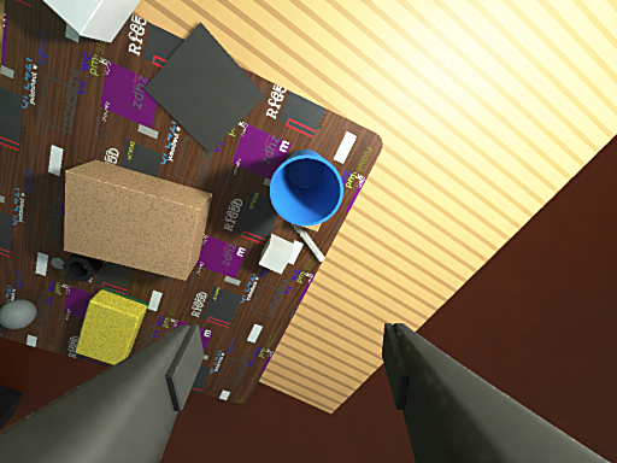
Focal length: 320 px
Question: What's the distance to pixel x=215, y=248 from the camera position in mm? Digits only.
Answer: 466

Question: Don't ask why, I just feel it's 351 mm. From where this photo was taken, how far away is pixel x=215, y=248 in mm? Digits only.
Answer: 466

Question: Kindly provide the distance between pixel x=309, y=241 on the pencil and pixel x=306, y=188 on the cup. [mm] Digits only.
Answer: 77

